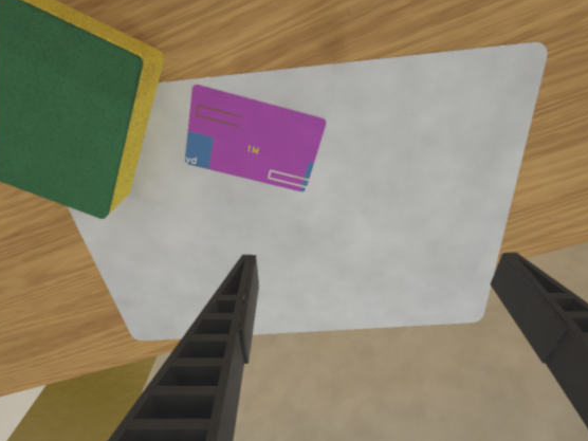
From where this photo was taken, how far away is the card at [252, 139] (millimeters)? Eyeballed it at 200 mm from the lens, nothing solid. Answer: about 218 millimetres
